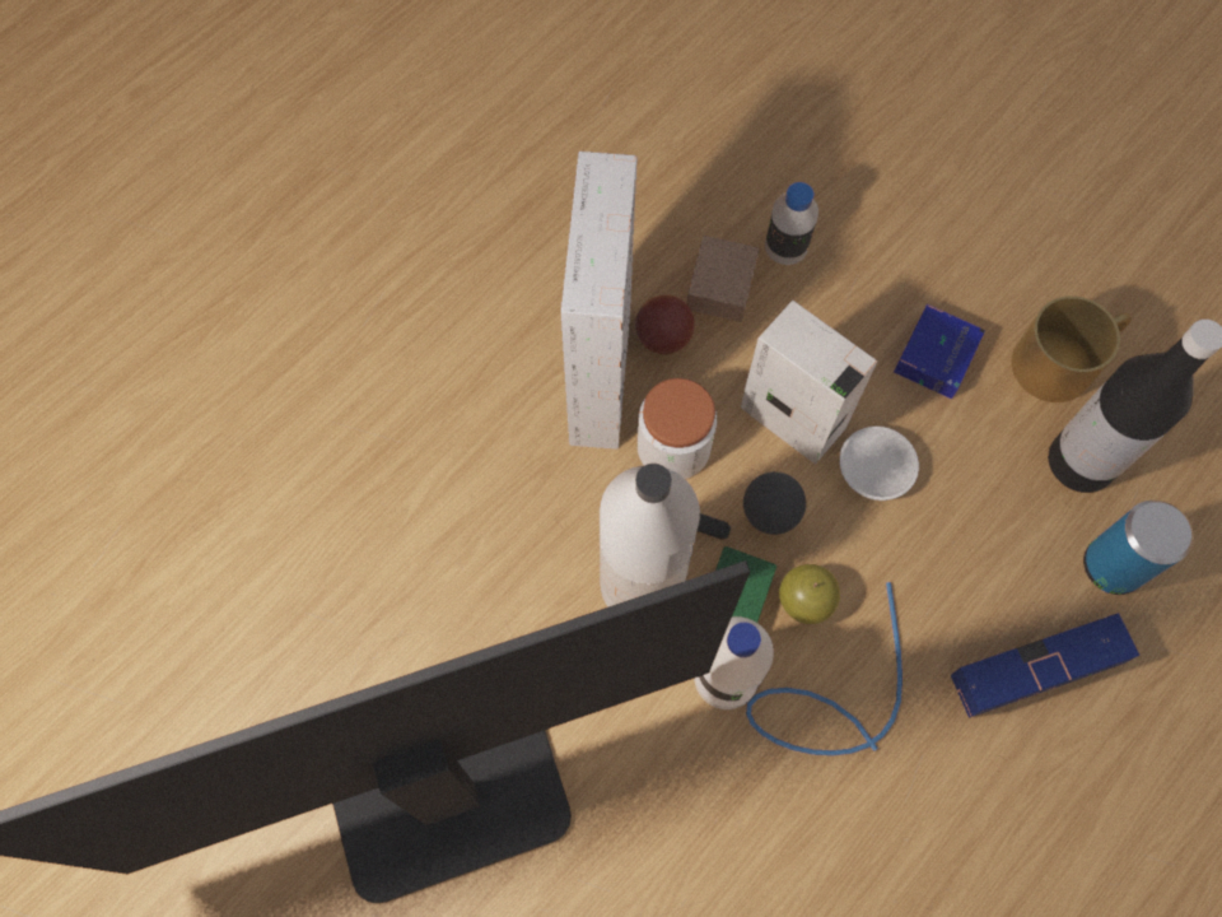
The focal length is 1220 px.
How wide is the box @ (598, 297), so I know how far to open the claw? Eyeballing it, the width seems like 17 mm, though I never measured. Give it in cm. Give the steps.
Depth: about 107.2 cm
Endpoints: (563, 297), (629, 302)
Size in the image = sqrt((629 - 563)^2 + (302 - 297)^2) = 66 px
True size = depth * size in the image / focal length = 107.2 * 66 / 1220 = 5.8 cm
